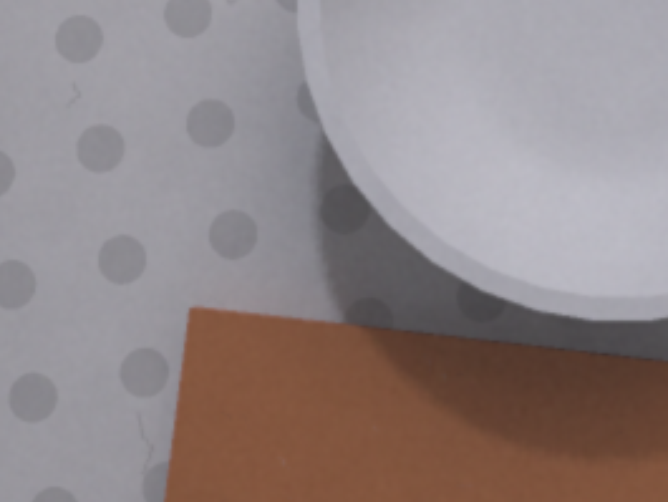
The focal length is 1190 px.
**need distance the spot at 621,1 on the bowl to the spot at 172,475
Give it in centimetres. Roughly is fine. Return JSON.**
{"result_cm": 10}

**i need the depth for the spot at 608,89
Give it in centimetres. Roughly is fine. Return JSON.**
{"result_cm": 17}

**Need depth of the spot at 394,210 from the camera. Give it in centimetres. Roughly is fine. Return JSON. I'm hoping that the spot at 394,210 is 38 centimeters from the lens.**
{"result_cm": 16}

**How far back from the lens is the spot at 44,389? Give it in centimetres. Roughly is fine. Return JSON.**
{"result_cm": 19}

